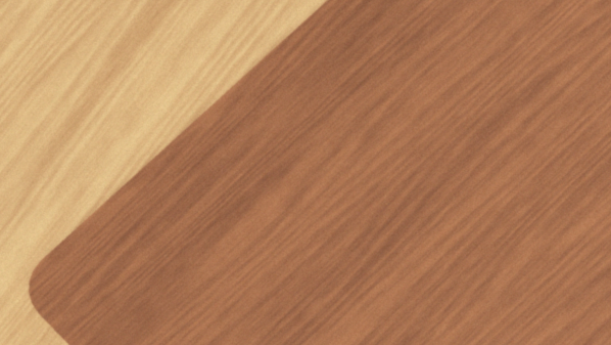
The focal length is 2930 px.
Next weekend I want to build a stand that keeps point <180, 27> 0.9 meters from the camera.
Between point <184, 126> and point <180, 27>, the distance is 0.034 meters.
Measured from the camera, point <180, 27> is 0.961 meters away.
